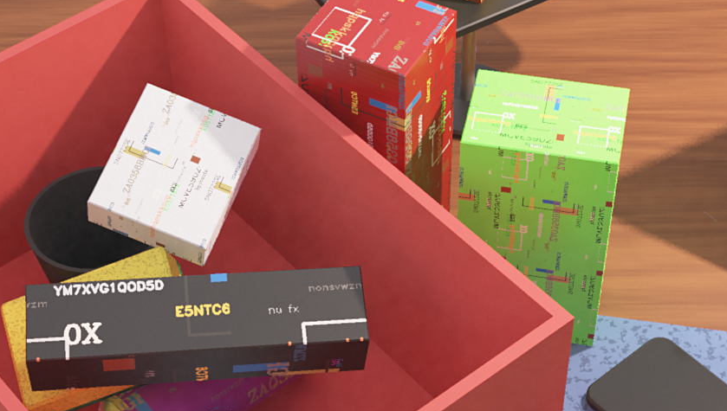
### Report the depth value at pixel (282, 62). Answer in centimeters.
125.8

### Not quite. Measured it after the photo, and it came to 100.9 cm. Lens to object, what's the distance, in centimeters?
100.9

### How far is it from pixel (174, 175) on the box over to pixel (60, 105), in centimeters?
10.9

